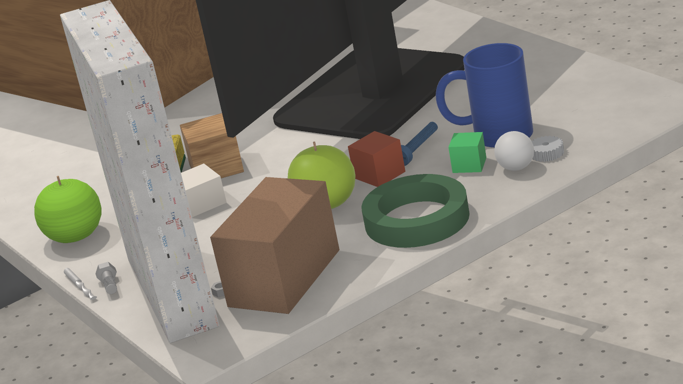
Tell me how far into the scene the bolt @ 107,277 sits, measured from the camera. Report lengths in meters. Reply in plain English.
The scene depth at the bolt @ 107,277 is 1.65 meters.
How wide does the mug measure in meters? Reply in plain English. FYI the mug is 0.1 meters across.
Measured across, the mug comes to 0.1 meters.
